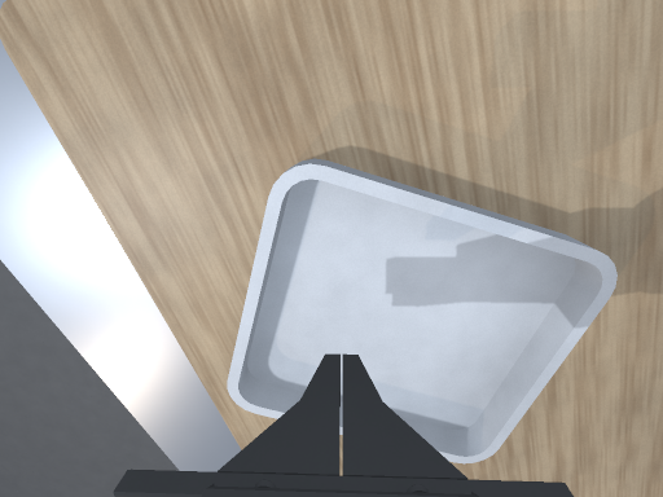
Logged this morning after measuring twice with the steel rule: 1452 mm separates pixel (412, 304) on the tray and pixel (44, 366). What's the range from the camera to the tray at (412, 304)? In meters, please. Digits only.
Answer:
0.164
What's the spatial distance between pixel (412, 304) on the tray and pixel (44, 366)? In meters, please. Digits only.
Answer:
1.452
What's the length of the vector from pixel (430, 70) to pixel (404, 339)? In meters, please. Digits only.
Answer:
0.131
